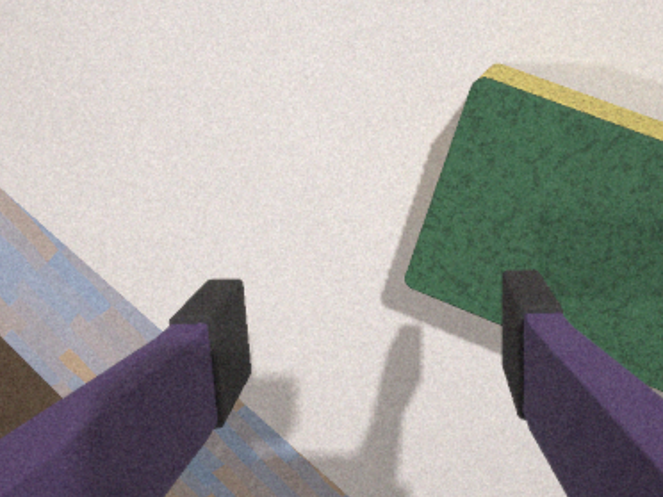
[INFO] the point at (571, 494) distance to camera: 9.9 cm
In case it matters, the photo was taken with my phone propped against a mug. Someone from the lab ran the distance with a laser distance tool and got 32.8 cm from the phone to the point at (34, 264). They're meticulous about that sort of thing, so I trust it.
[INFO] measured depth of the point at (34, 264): 32.8 cm
